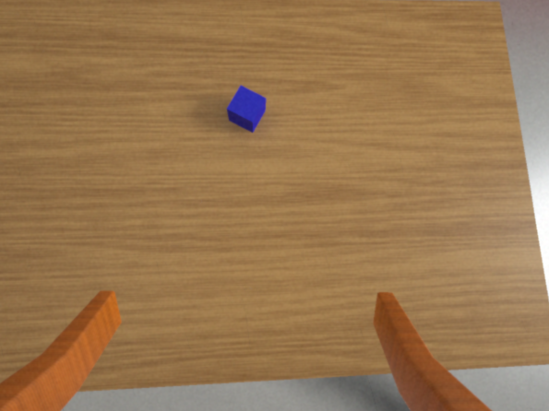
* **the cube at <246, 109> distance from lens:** 30.5 cm.
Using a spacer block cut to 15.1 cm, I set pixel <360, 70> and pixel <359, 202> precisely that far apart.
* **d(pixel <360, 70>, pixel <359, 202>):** 15.1 cm.
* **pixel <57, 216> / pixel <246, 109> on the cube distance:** 21.4 cm.
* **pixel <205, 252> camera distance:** 32.2 cm.
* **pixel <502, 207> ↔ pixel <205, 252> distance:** 31.8 cm.
